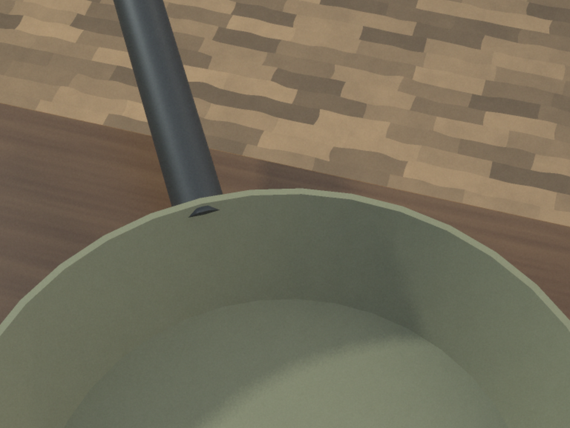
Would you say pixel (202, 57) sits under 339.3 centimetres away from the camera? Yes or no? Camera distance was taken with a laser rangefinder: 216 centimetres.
Yes

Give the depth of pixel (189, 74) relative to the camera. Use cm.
Around 213.1 centimetres

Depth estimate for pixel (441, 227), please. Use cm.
Around 57.6 centimetres

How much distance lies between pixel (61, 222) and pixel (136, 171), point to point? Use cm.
Around 5.8 centimetres

